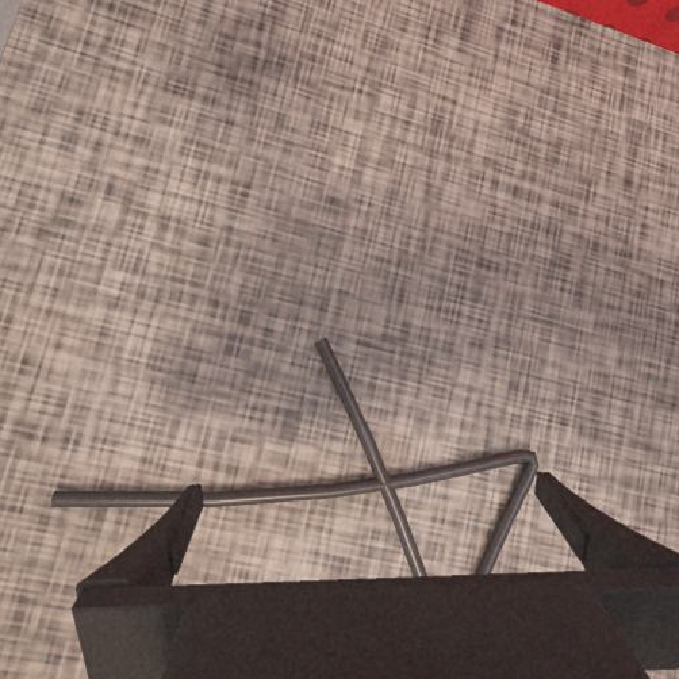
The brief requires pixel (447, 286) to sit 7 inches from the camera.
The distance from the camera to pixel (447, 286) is 9 inches.
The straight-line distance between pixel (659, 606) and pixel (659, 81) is 11 inches.
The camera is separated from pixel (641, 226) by 10 inches.
